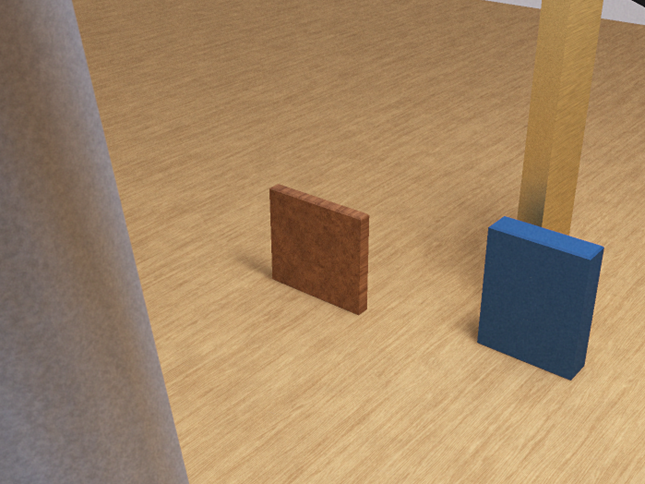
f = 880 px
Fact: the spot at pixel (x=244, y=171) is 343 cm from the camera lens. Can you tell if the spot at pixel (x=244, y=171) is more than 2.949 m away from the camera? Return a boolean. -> True
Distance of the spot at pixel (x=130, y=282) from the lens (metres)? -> Roughly 0.176 m
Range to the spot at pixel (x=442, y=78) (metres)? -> Roughly 4.485 m
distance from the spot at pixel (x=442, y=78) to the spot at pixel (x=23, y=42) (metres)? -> Roughly 4.475 m
